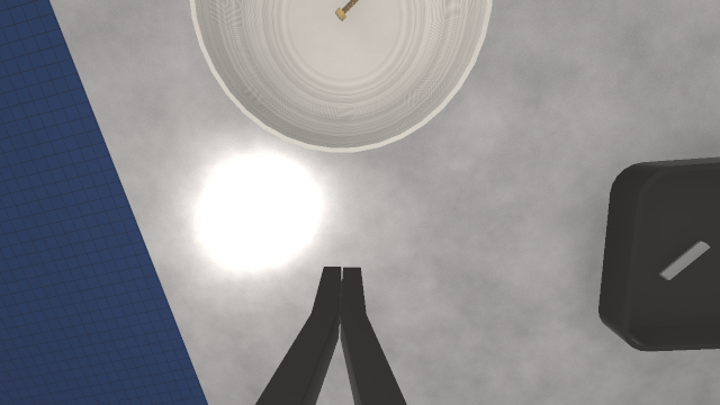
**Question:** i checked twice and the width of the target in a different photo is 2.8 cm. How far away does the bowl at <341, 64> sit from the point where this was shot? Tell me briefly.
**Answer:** The bowl at <341, 64> sits 22.7 cm from the camera.

